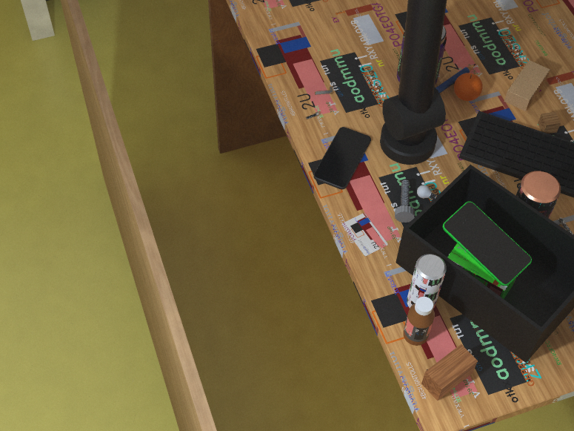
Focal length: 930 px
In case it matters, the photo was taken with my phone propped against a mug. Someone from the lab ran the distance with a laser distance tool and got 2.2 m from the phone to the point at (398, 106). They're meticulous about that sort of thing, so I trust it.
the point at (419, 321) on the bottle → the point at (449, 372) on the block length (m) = 0.12
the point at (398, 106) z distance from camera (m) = 2.2
